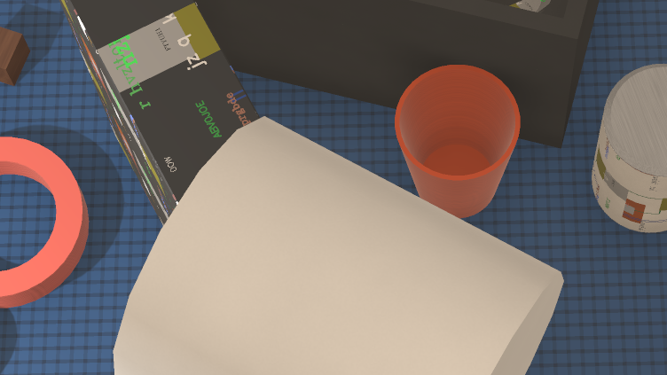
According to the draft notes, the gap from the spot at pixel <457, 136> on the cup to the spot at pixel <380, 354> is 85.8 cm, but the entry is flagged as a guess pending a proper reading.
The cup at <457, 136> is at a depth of 128.3 cm.
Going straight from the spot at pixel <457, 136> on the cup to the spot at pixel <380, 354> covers 70.1 cm.
